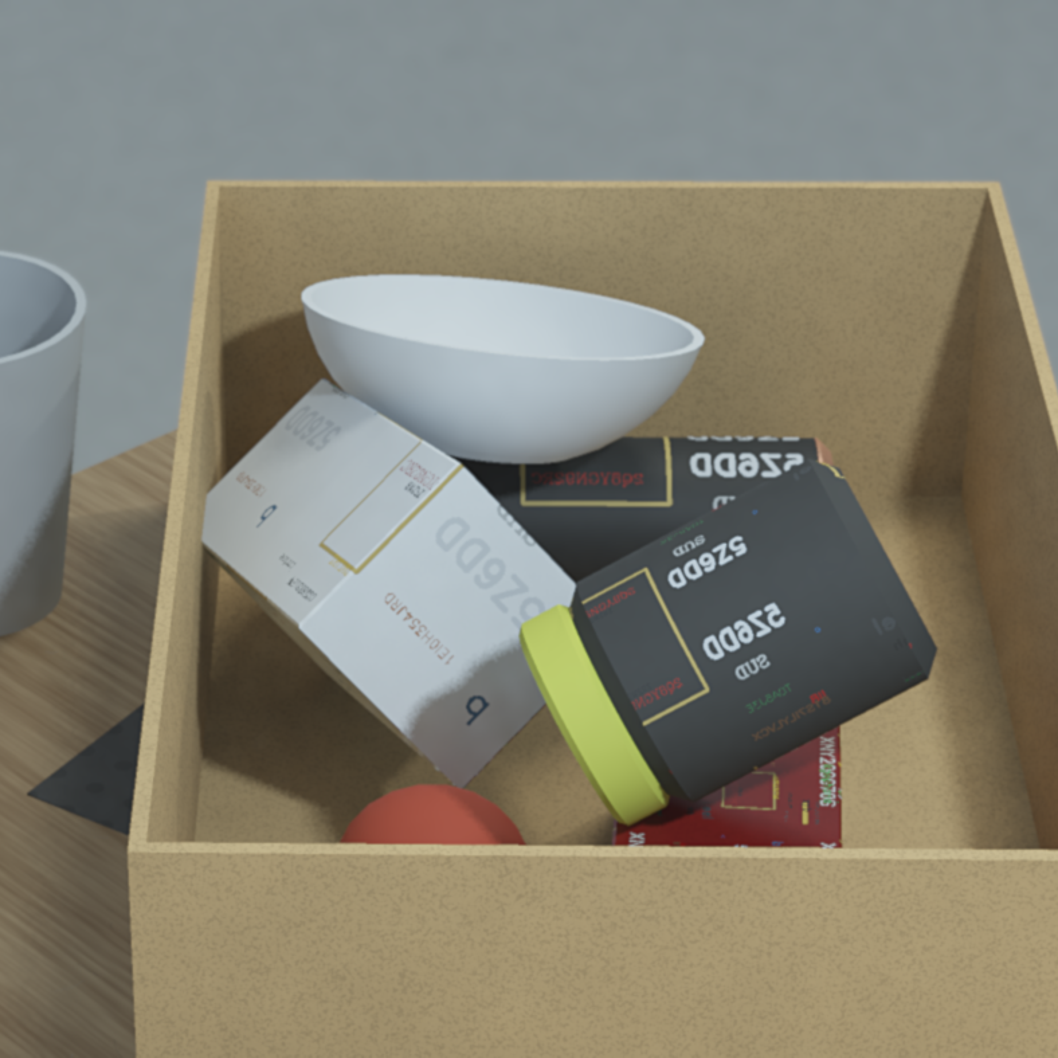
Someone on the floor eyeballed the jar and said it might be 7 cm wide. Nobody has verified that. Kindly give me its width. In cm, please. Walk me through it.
Distance: about 102.6 cm
Endpoints: (666, 534), (783, 753)
Size in pixels = sqrt((783 - 666)^2 + (753 - 534)^2) = 248 px
Focal length: about 3920 px
Physical size = distance * size in pixels / focal length = 102.6 * 248 / 3920 = 6.5 cm
